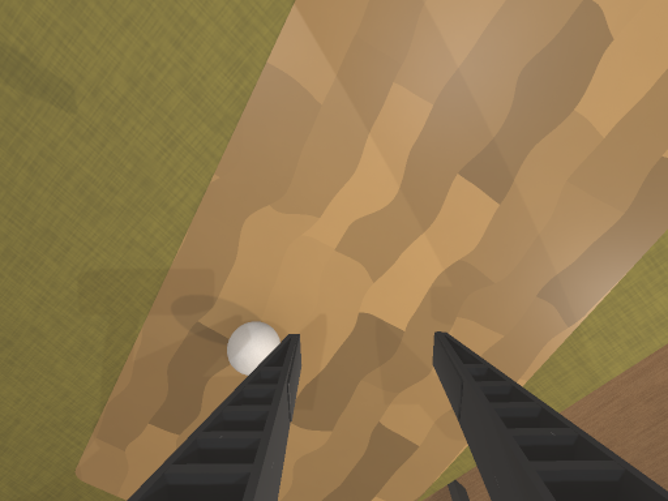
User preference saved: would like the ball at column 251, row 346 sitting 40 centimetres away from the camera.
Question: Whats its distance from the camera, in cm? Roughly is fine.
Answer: 26 centimetres

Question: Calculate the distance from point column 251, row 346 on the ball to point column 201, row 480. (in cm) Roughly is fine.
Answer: 19 centimetres

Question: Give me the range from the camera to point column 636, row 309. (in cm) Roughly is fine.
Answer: 28 centimetres

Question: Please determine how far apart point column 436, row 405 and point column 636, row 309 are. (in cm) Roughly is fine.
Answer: 18 centimetres

